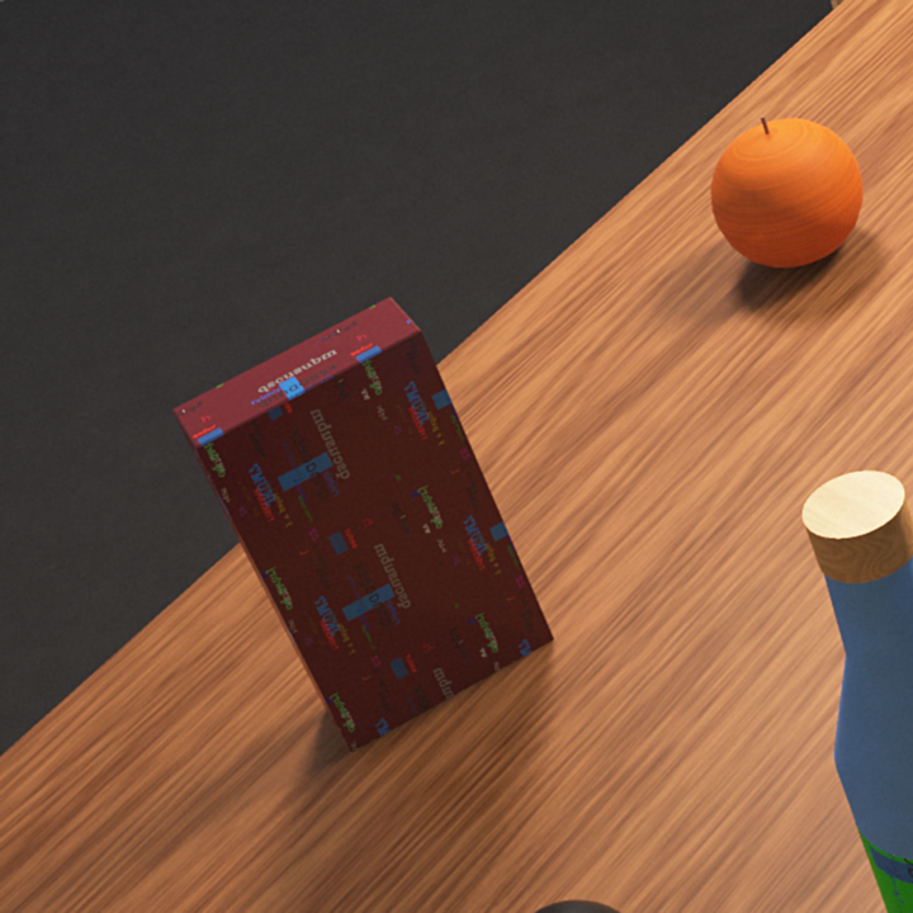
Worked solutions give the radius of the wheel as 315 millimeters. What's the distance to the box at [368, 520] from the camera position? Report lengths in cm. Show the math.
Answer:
Physical size ≈ 10.3 cm
Edge pixels: (260, 581), (479, 468)
Size in the image = √((479 − 260)² + (581 − 468)²) = 246 px
Focal length ≈ 2370 px
Depth = focal length × physical size / size in the image = 2370 × 10.3 / 246 = 99.2 cm
